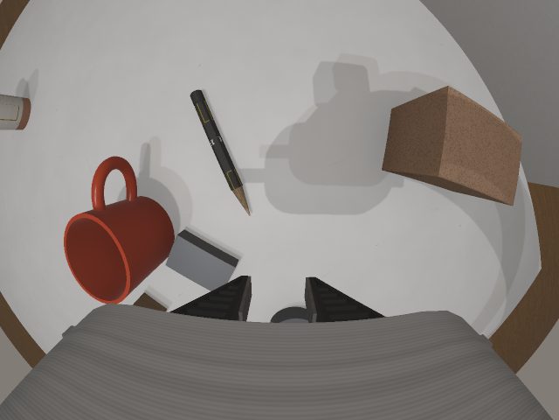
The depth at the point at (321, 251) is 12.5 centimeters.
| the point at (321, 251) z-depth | 12.5 centimeters |
